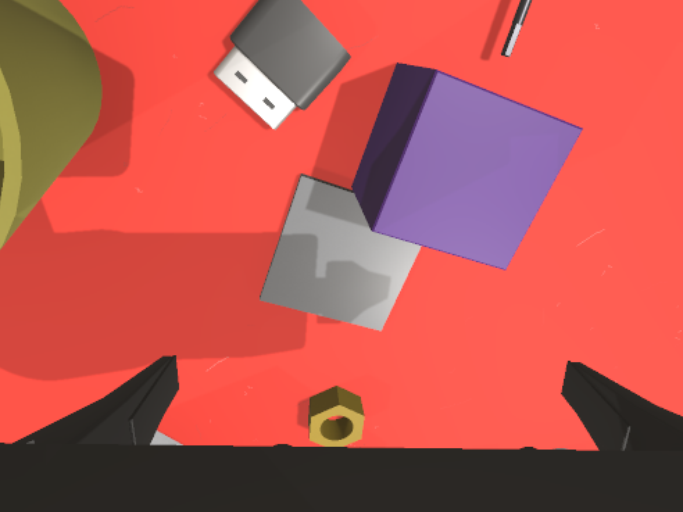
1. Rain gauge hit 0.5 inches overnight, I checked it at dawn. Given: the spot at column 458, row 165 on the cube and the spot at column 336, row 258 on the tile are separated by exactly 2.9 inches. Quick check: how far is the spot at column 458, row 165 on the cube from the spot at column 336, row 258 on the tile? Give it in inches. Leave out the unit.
2.9
